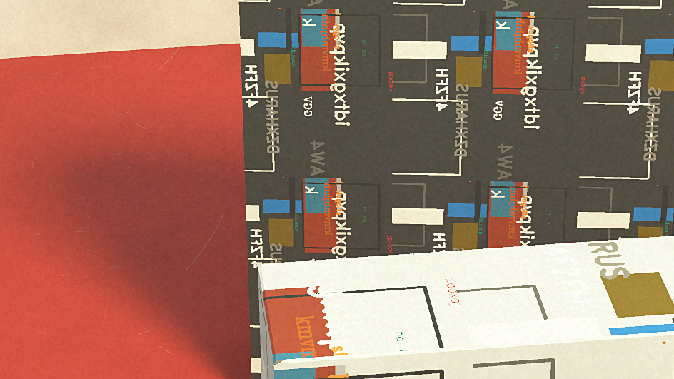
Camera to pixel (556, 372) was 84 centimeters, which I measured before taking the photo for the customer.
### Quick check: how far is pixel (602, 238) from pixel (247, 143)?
I get 19.8 centimeters.

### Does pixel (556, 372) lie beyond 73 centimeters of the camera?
Yes.

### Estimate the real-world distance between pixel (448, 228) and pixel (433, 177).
I get 3.3 centimeters.

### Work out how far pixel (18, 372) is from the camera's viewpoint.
The camera is 126.5 centimeters from pixel (18, 372).

